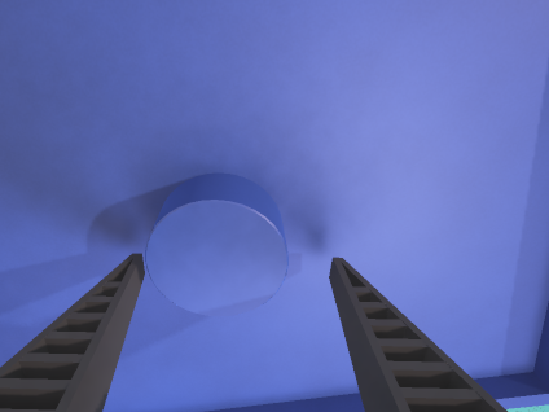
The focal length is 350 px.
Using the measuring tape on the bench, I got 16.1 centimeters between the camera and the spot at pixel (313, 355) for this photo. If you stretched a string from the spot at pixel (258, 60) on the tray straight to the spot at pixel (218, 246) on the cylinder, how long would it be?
5.6 centimeters
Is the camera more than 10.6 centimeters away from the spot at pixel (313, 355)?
yes
